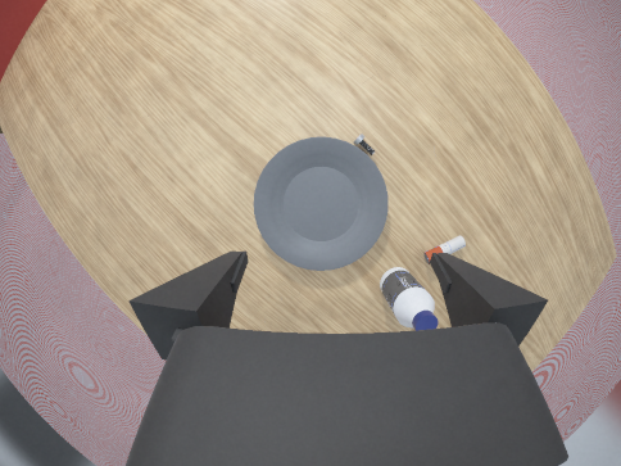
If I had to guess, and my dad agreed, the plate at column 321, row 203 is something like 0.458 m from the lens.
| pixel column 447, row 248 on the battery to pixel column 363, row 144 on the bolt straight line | 0.208 m. |
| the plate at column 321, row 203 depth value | 0.404 m. |
